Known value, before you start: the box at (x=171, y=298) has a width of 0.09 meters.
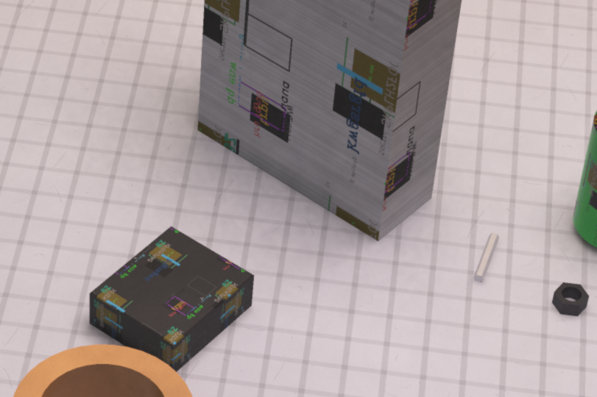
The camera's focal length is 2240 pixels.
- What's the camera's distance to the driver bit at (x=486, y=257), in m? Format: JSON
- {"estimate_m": 1.53}
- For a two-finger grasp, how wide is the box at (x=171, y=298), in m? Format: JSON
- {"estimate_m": 0.09}
